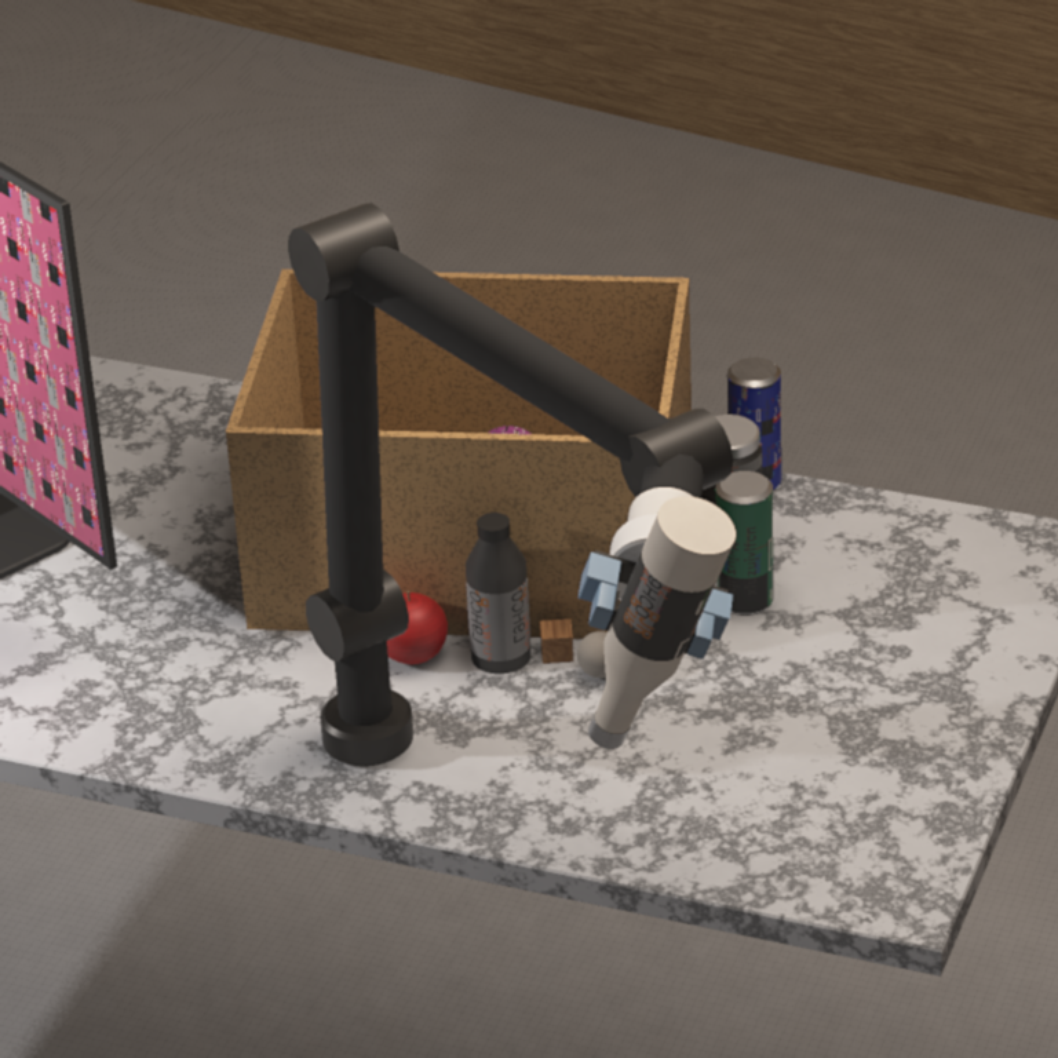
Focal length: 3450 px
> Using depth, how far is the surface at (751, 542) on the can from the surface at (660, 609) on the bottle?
Somewhere around 0.66 m.
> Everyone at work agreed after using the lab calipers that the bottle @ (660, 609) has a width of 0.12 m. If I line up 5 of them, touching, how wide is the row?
It works out to 0.6 m.
